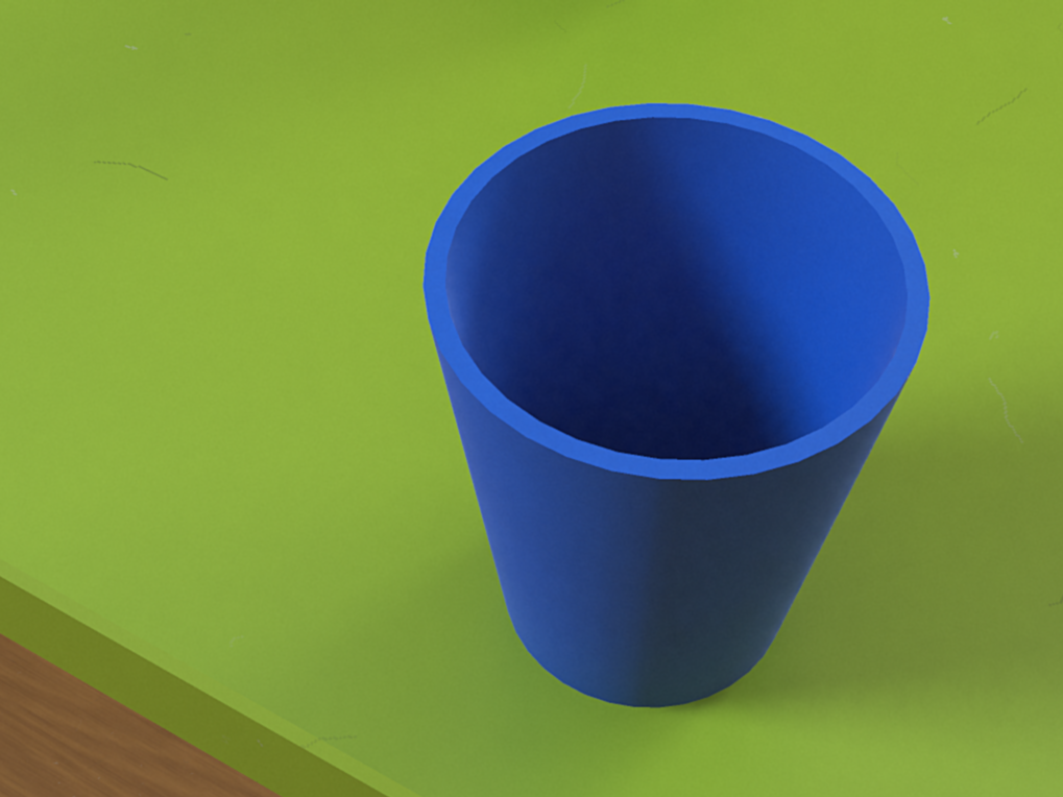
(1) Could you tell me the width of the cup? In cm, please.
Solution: Approximately 6.5 cm.
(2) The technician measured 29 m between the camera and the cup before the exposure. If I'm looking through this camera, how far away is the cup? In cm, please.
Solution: Roughly 29.1 cm. The 29 m figure must have the wrong number or unit.
